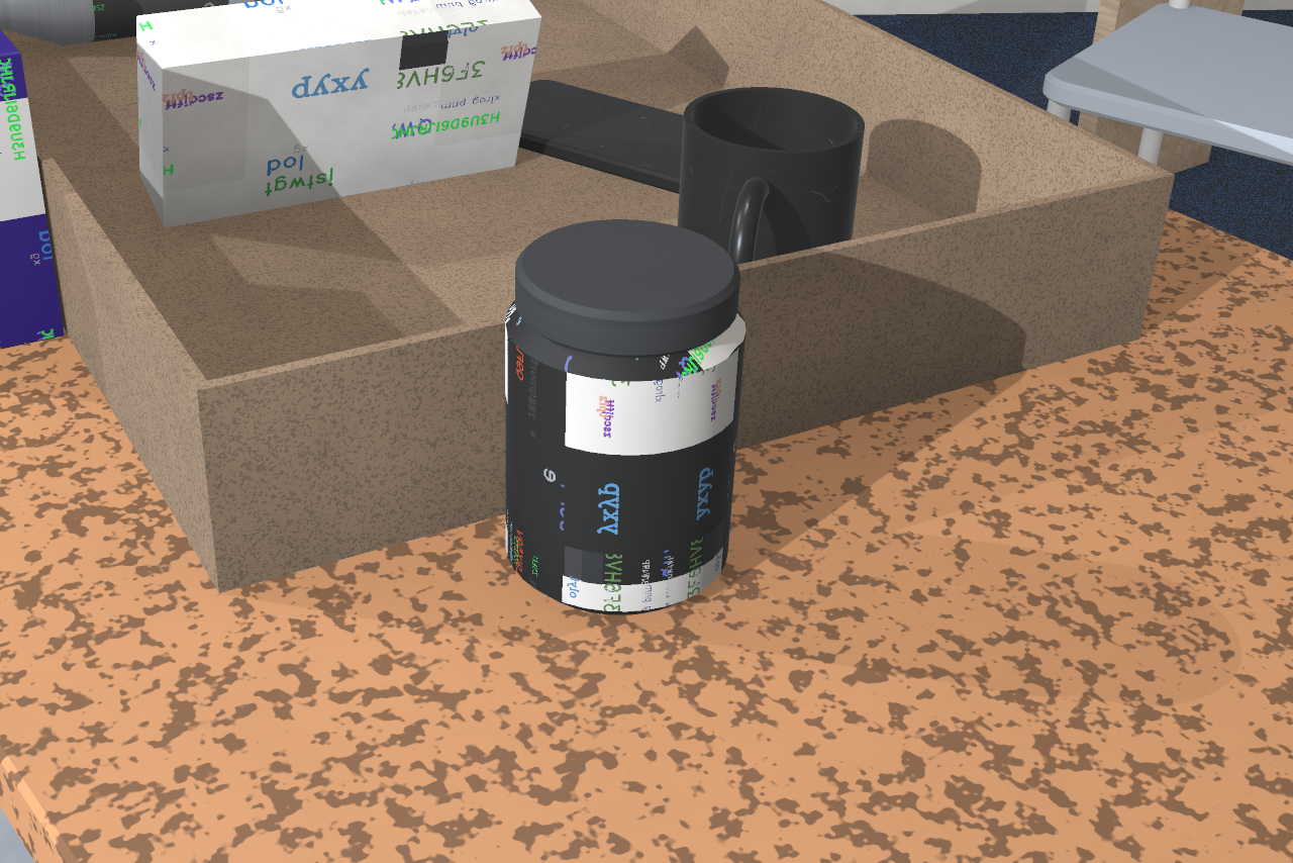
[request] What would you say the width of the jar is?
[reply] About 72 millimetres
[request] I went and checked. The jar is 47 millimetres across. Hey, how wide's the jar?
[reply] 47 millimetres
